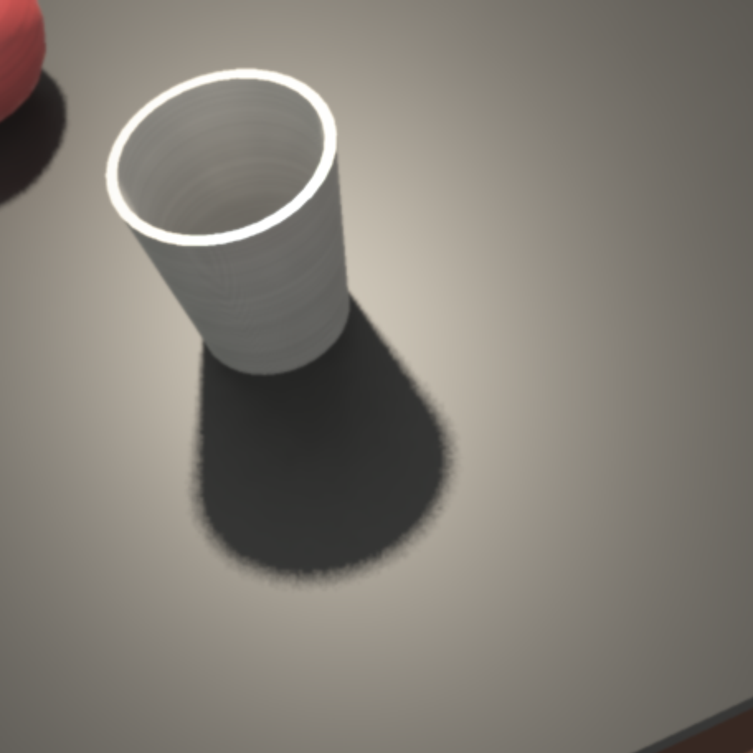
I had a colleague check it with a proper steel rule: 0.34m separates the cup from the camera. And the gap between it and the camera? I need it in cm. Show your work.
Depth ~ 34.0 cm (from the question)
There's nothing to calculate: the depth is 34.0 cm.
